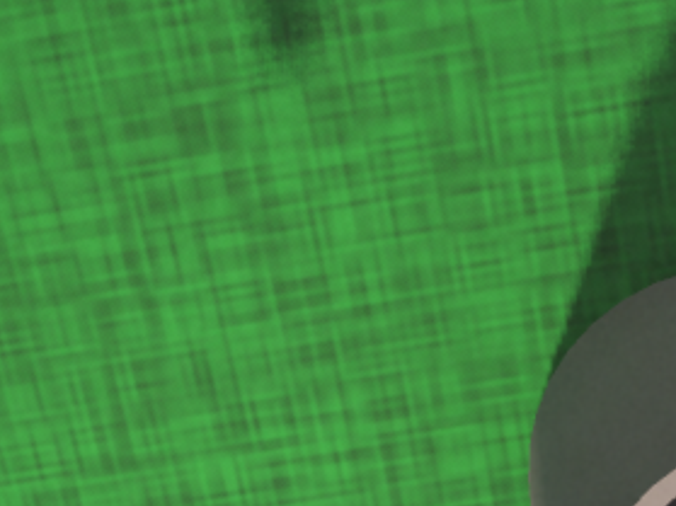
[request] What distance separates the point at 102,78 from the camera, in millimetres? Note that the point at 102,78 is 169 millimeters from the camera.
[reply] 169 millimeters
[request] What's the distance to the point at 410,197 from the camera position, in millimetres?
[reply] ~165 millimeters
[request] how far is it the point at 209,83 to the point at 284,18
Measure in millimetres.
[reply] ~15 millimeters
